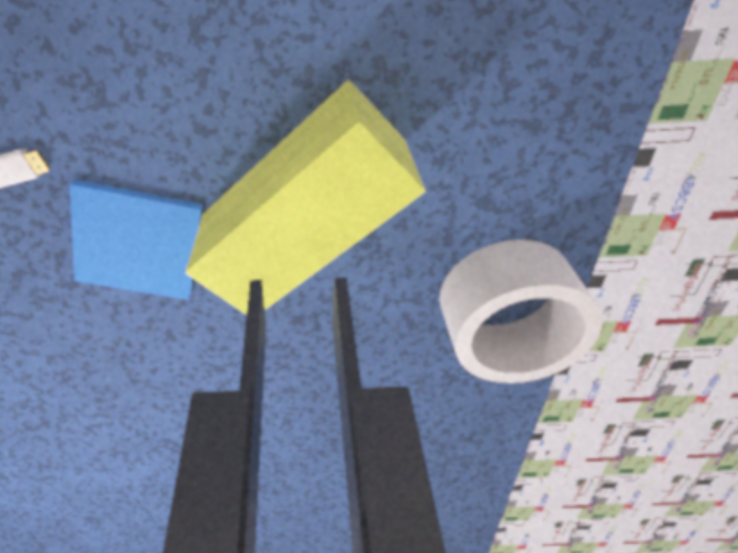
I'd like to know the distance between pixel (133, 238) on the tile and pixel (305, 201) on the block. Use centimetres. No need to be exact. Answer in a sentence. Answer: The vector from pixel (133, 238) on the tile to pixel (305, 201) on the block has a length of 15 centimeters.
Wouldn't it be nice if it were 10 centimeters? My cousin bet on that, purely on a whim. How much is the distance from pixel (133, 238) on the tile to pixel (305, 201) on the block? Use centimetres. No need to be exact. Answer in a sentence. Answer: The distance from pixel (133, 238) on the tile to pixel (305, 201) on the block is 15 centimeters.
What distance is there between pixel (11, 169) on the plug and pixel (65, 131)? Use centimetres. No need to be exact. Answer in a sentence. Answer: Measured in 3D, the distance from pixel (11, 169) on the plug to pixel (65, 131) is 4 centimeters.
